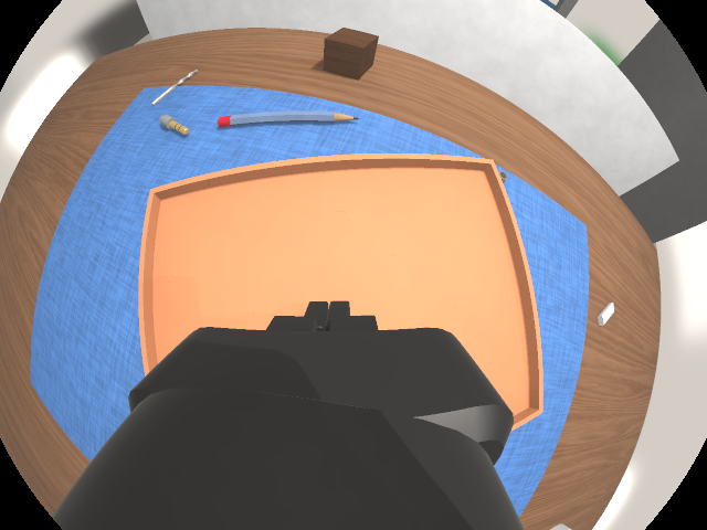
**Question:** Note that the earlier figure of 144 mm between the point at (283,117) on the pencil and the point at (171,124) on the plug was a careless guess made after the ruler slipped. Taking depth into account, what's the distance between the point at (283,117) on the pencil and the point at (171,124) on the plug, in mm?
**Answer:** 109 mm

